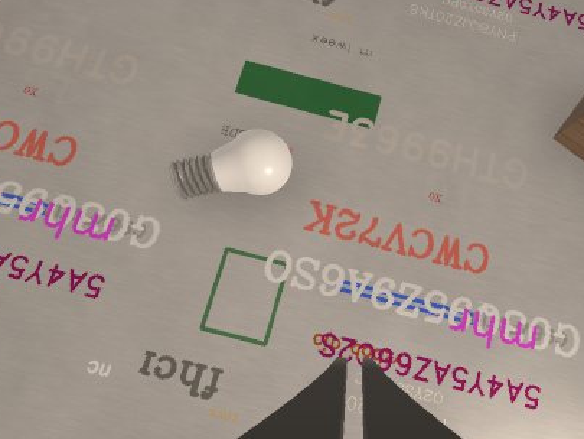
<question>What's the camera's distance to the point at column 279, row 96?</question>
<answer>29.9 cm</answer>
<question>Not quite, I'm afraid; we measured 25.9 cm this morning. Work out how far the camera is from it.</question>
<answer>25.9 cm</answer>
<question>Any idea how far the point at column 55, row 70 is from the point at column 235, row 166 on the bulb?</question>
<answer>14.5 cm</answer>
